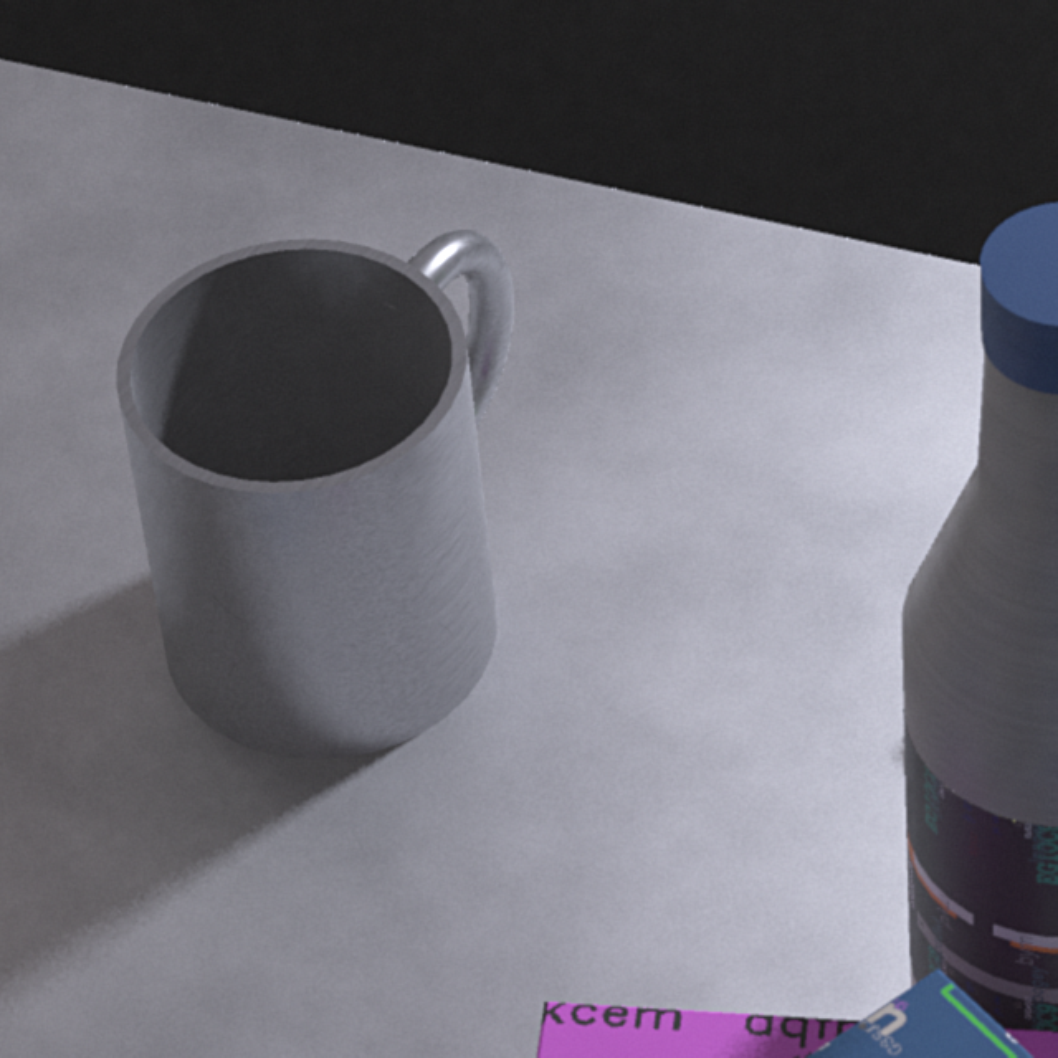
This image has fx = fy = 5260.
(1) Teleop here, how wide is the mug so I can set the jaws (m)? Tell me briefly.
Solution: Roughly 0.073 meters.
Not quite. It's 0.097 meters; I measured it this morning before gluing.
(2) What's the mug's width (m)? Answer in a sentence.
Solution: The stated value is 0.097 meters.
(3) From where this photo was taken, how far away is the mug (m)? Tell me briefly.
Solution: 1.46 meters from the camera.
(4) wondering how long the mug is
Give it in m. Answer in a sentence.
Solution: It's 0.15 meters long.
